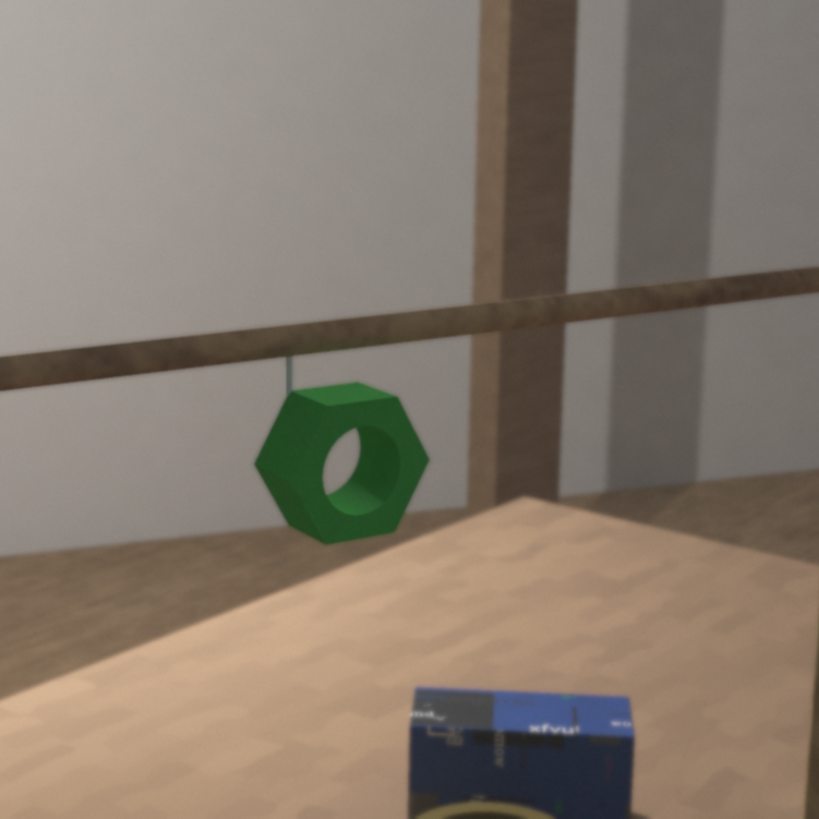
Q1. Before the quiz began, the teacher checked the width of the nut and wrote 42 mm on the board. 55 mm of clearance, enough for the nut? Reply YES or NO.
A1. YES.

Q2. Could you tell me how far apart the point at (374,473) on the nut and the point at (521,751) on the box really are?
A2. 771 mm.

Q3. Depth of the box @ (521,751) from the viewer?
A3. 1215 mm.

